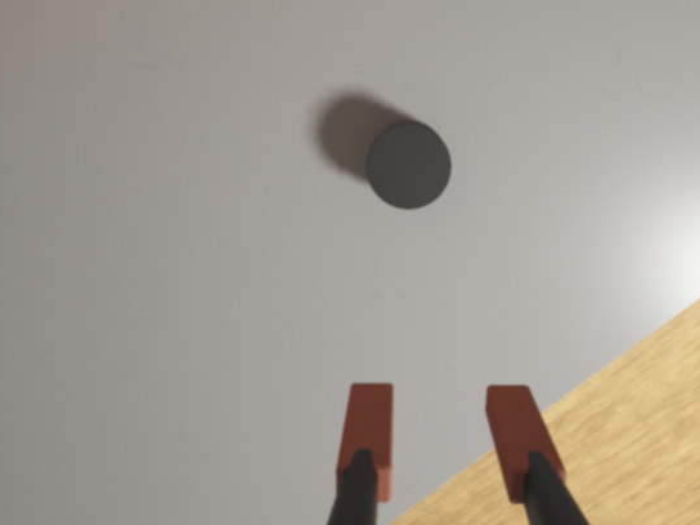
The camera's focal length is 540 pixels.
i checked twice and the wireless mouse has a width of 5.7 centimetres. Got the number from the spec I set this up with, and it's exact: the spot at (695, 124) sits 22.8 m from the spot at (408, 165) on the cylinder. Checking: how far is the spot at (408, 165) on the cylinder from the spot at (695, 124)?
Roughly 22.8 centimetres. The 22.8 m figure must have the wrong number or unit.
